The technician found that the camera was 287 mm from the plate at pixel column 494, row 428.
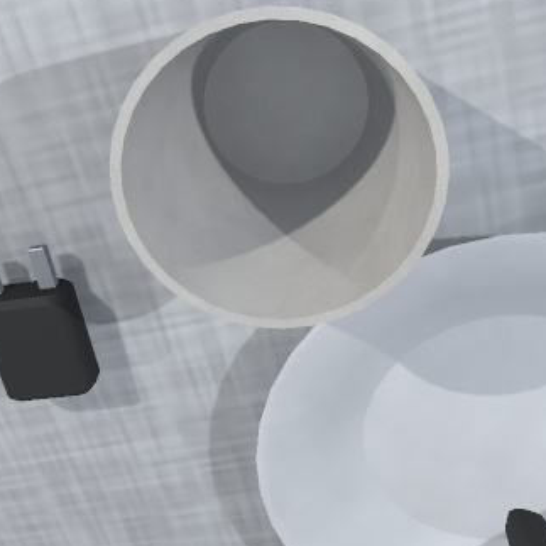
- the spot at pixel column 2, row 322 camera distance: 261 mm
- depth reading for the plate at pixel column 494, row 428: 287 mm
